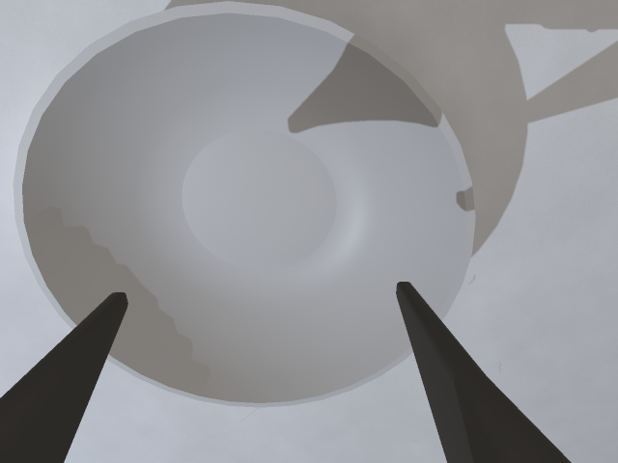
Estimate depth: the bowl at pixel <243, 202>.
around 202 mm
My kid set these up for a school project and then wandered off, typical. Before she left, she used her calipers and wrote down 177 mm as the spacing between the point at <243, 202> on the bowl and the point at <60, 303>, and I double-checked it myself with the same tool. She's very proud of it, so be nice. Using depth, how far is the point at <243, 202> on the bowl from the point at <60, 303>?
177 mm
